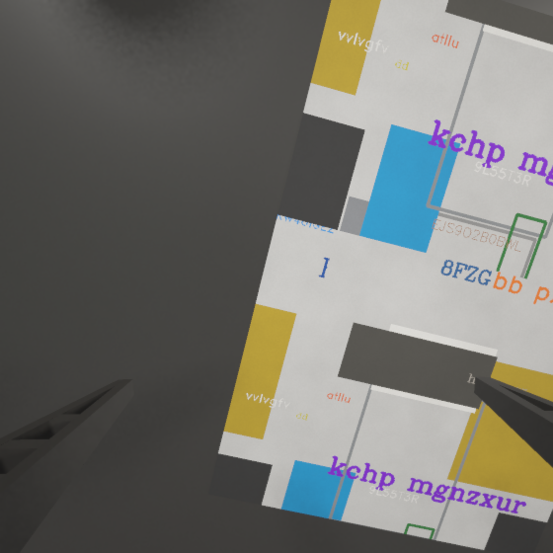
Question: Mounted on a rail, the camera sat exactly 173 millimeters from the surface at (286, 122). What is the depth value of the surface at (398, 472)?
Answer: It's 205 millimeters away.

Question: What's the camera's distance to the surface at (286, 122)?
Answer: The stated value is 173 millimeters.

